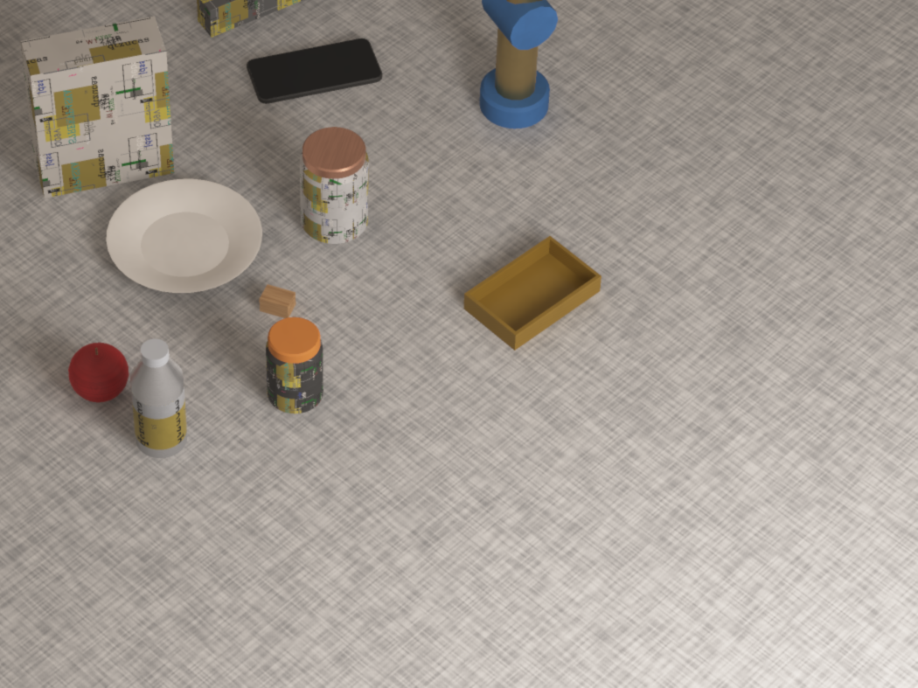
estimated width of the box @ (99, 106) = 0.5 ft.
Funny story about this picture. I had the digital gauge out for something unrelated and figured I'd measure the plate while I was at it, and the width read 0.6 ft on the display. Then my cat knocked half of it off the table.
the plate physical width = 0.6 ft.
